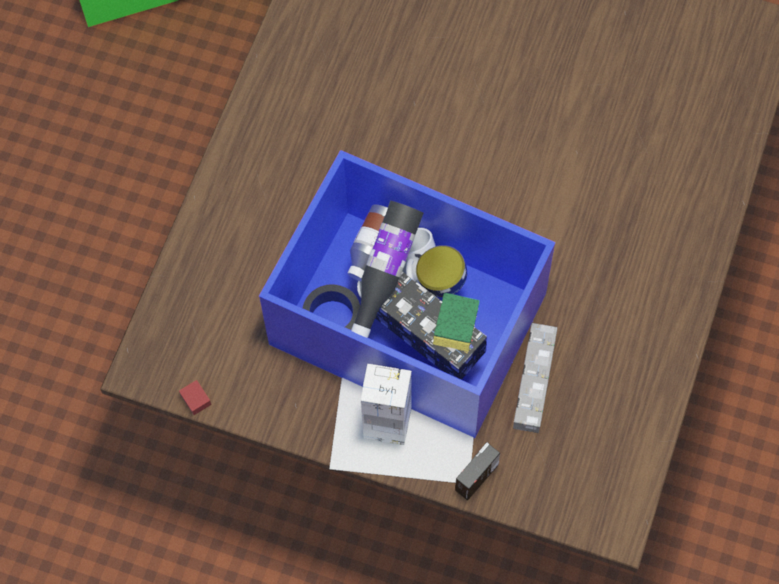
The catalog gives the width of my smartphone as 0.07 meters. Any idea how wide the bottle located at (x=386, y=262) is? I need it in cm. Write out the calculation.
Distance: about 290.2 cm
Endpoints: (367, 264), (400, 276)
Size in the image = sqrt((400 - 367)^2 + (276 - 264)^2) = 35 px
Focal length: about 1750 px
Physical size = distance * size in the image / focal length = 290.2 * 35 / 1750 = 5.8 cm
